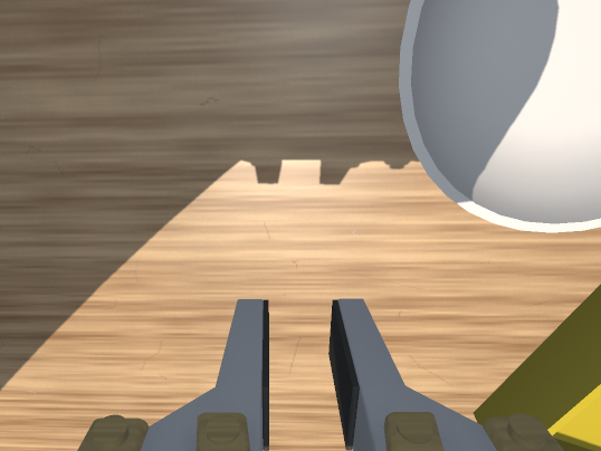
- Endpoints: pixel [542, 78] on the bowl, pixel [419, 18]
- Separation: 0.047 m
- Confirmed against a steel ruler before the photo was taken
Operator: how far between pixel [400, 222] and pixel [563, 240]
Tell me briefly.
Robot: Straight-line distance, pixel [400, 222] to pixel [563, 240]: 0.057 m.
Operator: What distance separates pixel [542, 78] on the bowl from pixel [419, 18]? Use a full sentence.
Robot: The distance from pixel [542, 78] on the bowl to pixel [419, 18] is 0.047 m.
